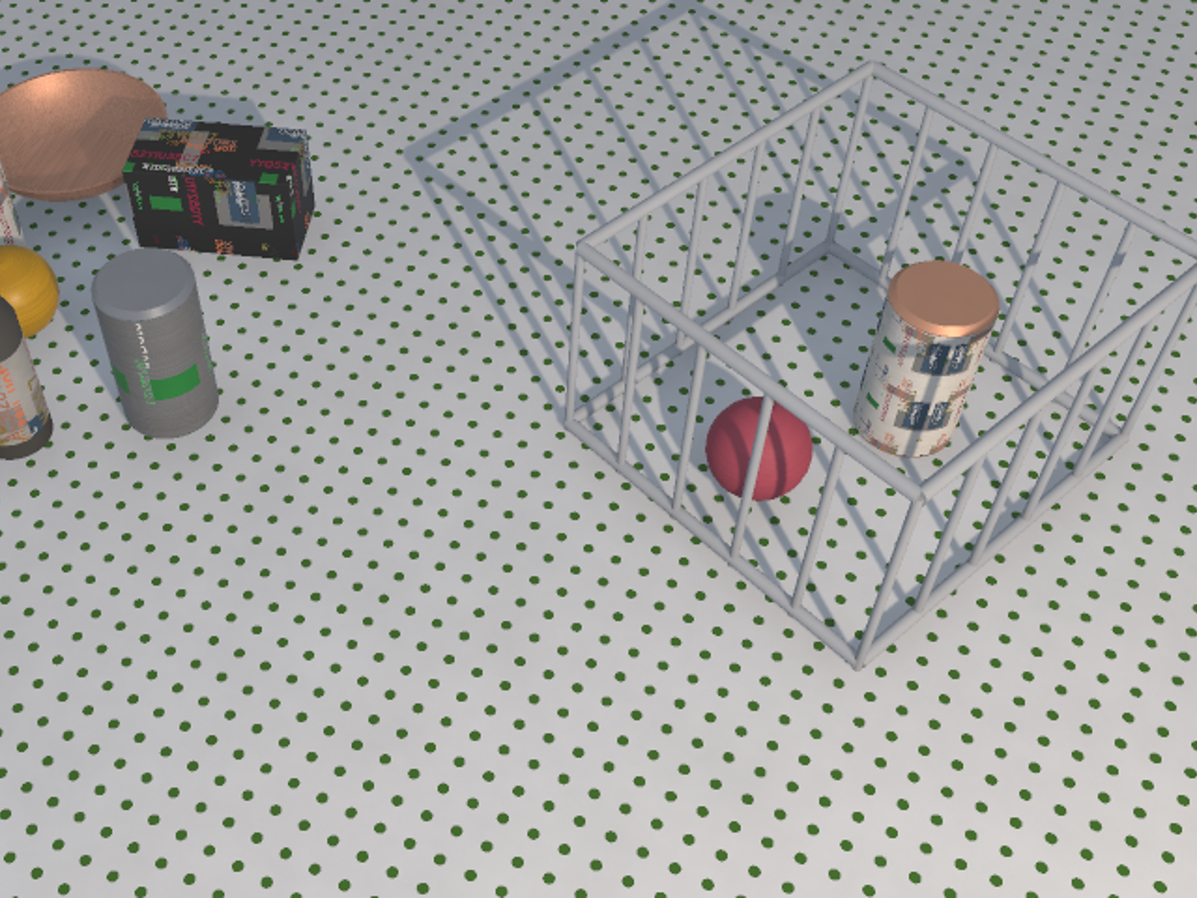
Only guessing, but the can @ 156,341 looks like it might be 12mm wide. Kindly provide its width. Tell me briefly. In reality, the can @ 156,341 is 63mm wide.
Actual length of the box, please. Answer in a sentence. The span of the box along its longest direction is 141mm.
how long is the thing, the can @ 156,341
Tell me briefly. Along its longest axis, the can @ 156,341 measures 131mm.
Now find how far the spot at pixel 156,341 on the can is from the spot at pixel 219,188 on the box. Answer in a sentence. The 3D distance between the spot at pixel 219,188 on the box and the spot at pixel 156,341 on the can comes to 188mm.
